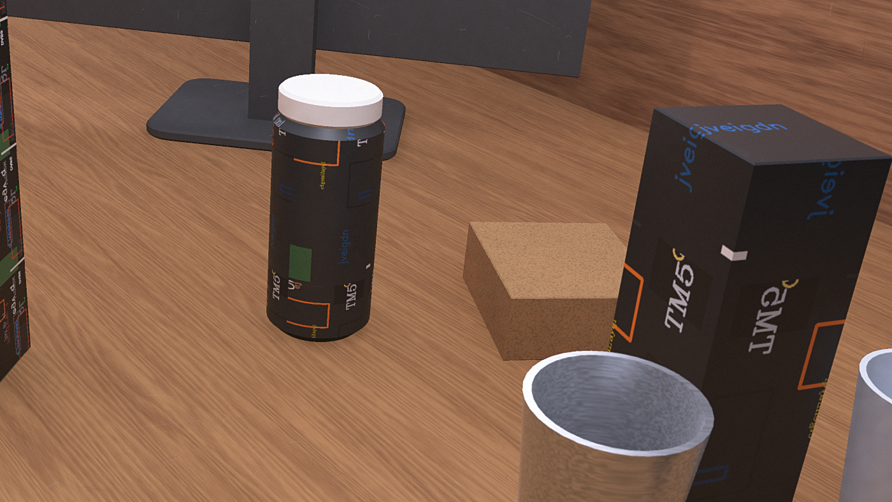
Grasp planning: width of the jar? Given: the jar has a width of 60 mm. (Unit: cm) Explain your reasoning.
Real size: about 6.0 cm (from the question)
No estimate is needed, so the answer is 6.0 cm.
